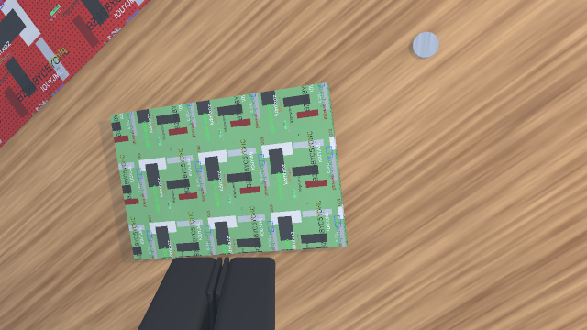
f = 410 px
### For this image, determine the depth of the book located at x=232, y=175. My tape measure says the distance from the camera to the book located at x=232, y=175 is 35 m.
About 35 centimetres, going by the photo. Is 35 m a typo?

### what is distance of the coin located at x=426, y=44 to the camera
Roughly 32 centimetres from the viewpoint.

